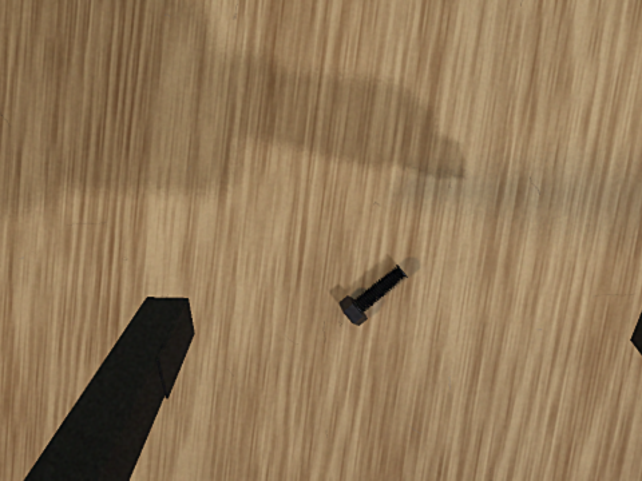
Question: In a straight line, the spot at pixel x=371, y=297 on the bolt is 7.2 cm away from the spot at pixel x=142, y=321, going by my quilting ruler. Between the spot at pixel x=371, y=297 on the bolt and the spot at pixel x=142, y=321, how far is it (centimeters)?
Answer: 7.2 cm

